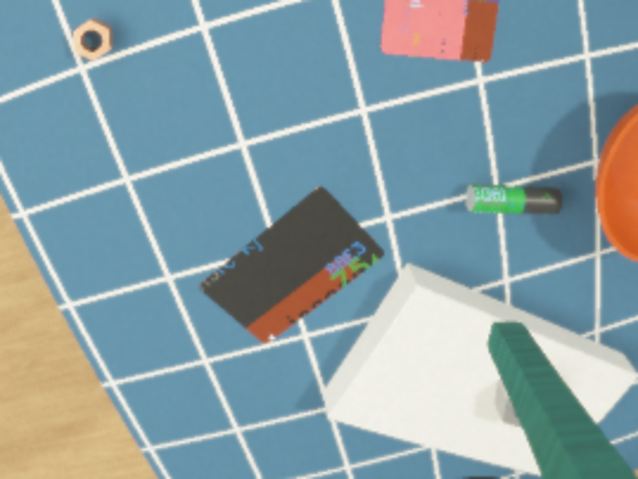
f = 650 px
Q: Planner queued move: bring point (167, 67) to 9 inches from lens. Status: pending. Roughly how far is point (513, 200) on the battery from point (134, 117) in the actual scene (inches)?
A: about 7.5 inches
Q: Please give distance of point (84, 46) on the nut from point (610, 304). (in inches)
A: about 13 inches
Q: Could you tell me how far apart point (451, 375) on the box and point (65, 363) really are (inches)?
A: about 37.2 inches
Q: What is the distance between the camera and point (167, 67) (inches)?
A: about 11.1 inches
